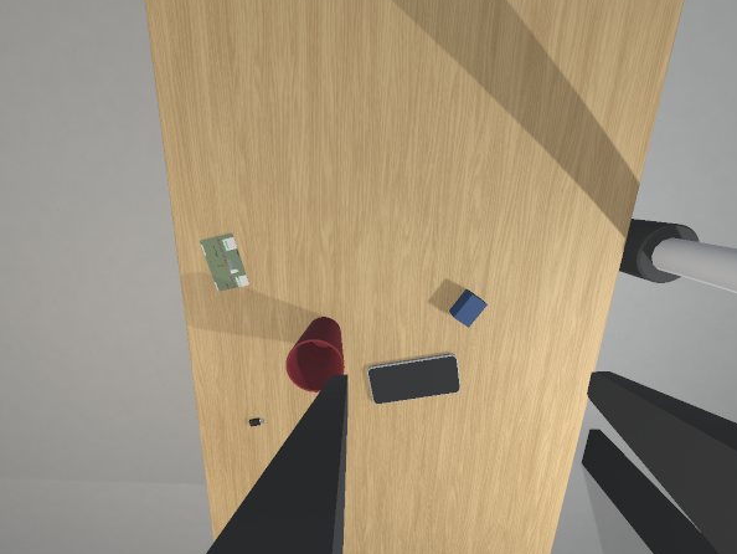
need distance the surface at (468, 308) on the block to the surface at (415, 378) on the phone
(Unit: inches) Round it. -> The direct distance between the surface at (468, 308) on the block and the surface at (415, 378) on the phone works out to 6 inches.
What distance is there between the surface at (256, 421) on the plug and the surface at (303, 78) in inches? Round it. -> The 3D distance between the surface at (256, 421) on the plug and the surface at (303, 78) comes to 22 inches.
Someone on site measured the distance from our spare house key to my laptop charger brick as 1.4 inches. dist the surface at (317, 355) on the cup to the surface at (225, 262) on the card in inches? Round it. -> As the crow flies, the surface at (317, 355) on the cup to the surface at (225, 262) on the card is 8 inches.
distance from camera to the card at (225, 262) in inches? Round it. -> The range from the camera to the card at (225, 262) is 20 inches.
